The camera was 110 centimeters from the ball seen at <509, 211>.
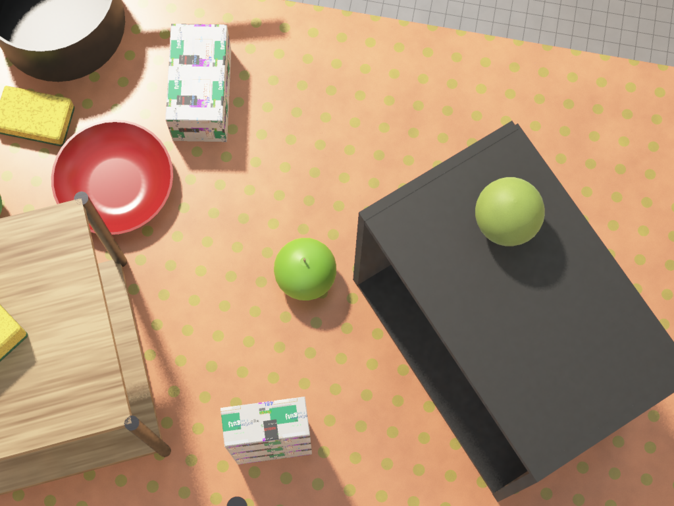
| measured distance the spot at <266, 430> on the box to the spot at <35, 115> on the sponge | 52.5 centimeters |
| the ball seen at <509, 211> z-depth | 110 centimeters |
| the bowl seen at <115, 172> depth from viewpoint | 145.2 centimeters |
